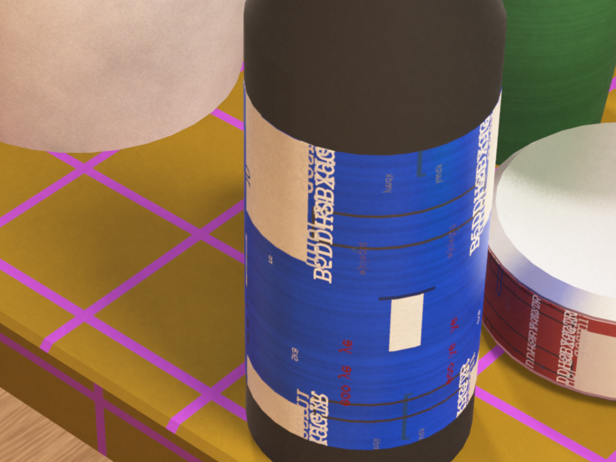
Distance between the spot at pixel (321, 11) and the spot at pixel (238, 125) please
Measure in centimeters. Close to 20 cm.
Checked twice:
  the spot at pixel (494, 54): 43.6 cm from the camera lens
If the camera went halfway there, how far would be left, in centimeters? That comes to 21.8 cm.
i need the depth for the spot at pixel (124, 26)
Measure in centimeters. It's 56.2 cm away.
